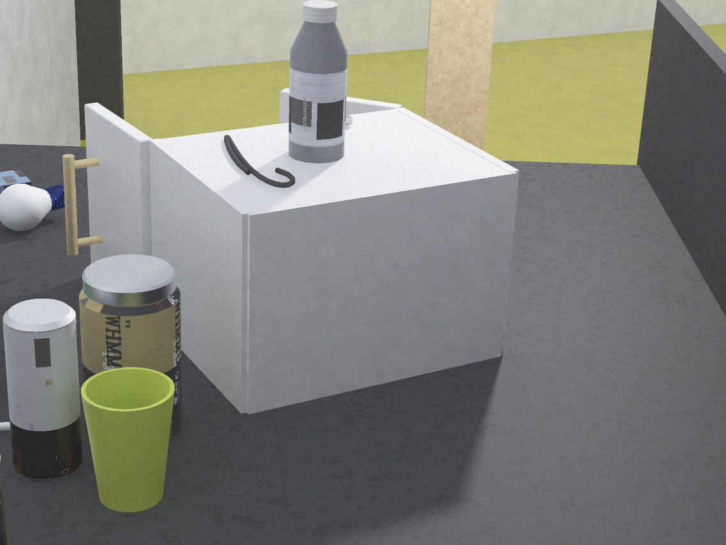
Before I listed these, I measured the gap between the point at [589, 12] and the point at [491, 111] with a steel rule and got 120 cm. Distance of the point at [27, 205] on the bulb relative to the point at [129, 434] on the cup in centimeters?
61.5 cm
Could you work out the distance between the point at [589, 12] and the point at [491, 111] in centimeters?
120 cm
